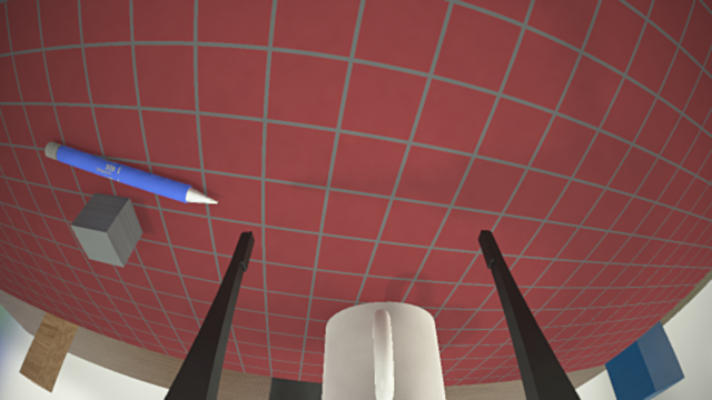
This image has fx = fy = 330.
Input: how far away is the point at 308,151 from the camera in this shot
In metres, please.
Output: It's roughly 0.147 meters from the lens.
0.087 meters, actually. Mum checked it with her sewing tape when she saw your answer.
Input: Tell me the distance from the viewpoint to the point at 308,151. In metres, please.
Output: That's 0.087 meters.
